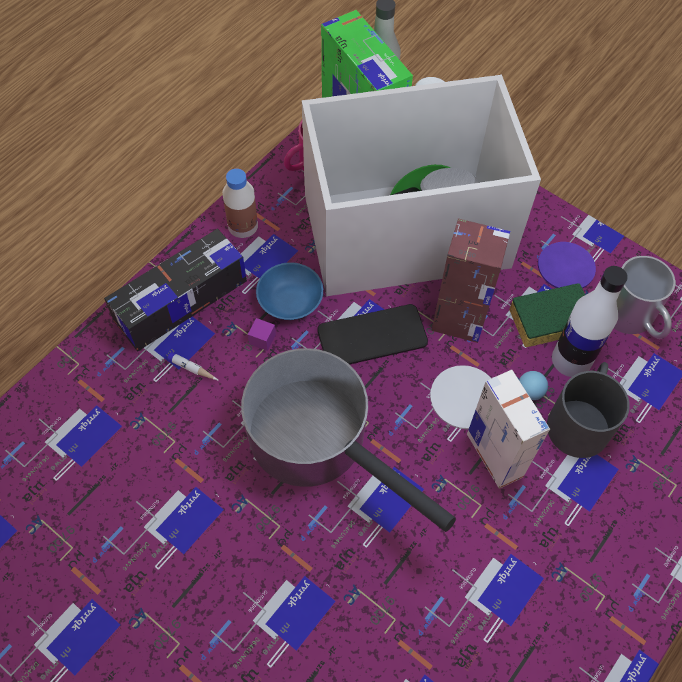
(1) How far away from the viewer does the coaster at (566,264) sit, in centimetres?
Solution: 140.7 centimetres
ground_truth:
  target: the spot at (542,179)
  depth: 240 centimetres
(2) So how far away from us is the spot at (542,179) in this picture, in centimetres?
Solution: 240 centimetres
